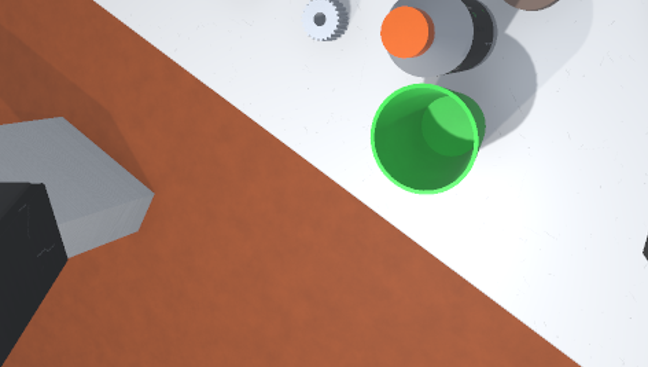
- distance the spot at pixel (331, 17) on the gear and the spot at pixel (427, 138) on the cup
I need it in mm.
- 127 mm
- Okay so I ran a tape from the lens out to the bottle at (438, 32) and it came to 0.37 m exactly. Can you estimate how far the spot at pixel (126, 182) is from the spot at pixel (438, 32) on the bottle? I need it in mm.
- 1670 mm
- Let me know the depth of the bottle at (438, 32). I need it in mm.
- 370 mm
